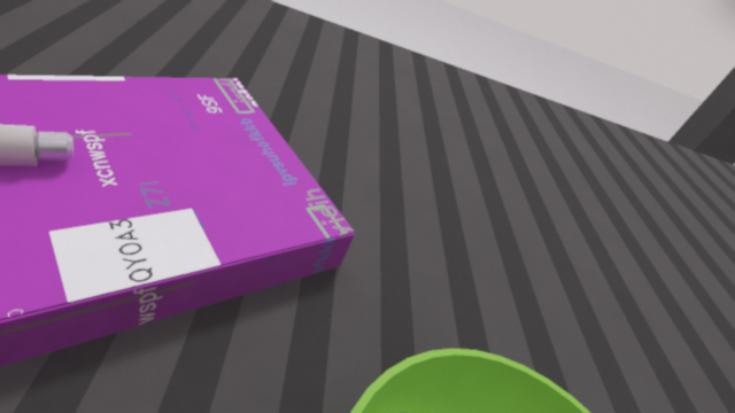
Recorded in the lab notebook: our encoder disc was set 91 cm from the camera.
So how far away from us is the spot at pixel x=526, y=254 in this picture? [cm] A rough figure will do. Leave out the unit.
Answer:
33
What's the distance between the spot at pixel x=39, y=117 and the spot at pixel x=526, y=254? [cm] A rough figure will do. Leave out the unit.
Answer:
31
